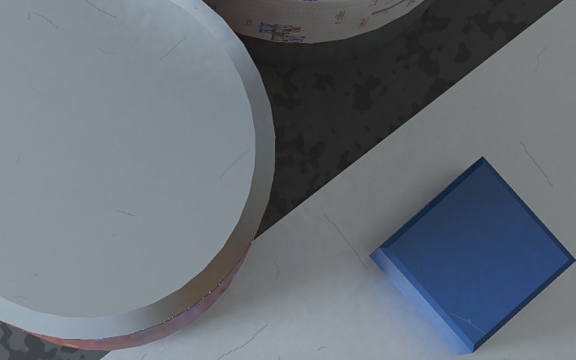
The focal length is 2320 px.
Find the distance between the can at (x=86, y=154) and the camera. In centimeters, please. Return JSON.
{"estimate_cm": 44.4}
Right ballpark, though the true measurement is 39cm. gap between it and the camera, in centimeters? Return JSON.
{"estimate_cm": 39}
